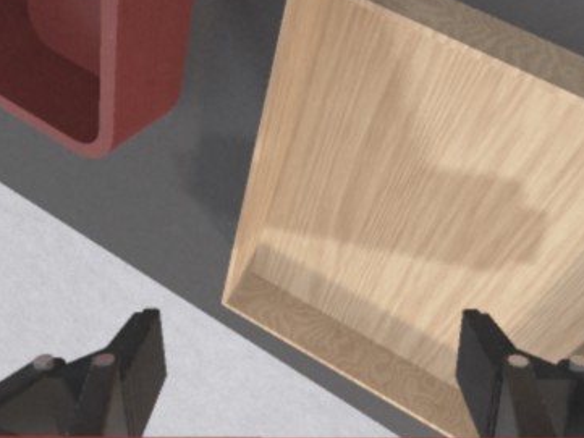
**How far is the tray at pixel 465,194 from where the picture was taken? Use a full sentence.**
The range from the camera to the tray at pixel 465,194 is 23.2 centimeters.

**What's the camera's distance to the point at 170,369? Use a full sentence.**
Seen from the camera, the point at 170,369 lies at a depth of 224.1 centimeters.

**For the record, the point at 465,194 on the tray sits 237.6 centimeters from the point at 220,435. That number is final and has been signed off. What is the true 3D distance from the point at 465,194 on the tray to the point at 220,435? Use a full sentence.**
From the point at 465,194 on the tray to the point at 220,435 it is 237.6 centimeters.

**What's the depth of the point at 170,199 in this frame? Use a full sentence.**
The point at 170,199 has a depth from the camera of 33 centimeters.

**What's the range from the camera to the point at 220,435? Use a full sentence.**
The camera depth at the point at 220,435 is 237.7 centimeters.

